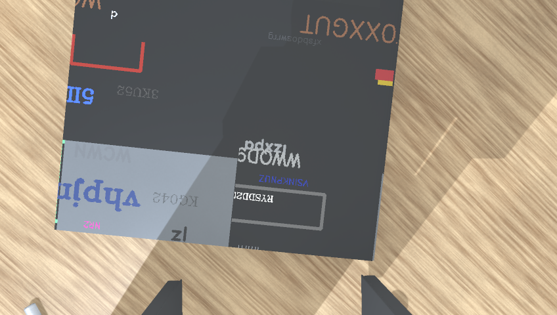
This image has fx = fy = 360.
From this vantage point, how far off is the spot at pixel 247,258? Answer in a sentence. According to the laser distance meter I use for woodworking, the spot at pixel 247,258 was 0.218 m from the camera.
The distance between the lens and the spot at pixel 247,258 is 0.218 m.
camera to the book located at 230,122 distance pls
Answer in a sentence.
The book located at 230,122 has a depth from the camera of 0.196 m.
